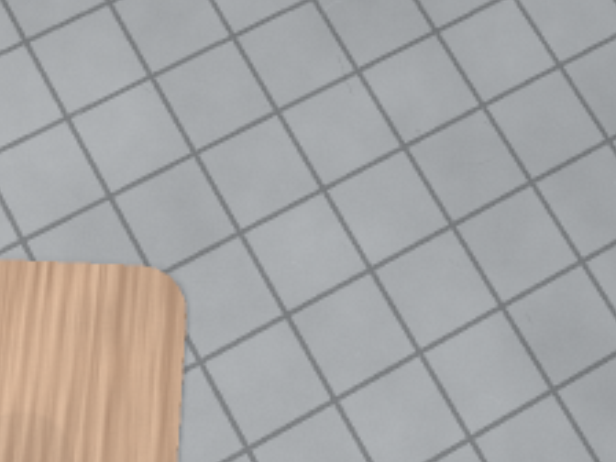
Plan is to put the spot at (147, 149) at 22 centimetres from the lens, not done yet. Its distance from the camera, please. 41 centimetres
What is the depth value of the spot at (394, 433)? 38.6 centimetres
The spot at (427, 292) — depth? 40 centimetres
